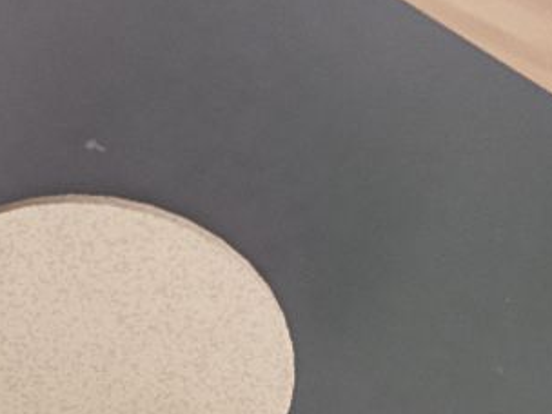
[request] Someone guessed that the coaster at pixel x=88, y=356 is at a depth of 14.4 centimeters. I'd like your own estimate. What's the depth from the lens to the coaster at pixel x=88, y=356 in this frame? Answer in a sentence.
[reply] The depth of the coaster at pixel x=88, y=356 is 15.8 centimeters.
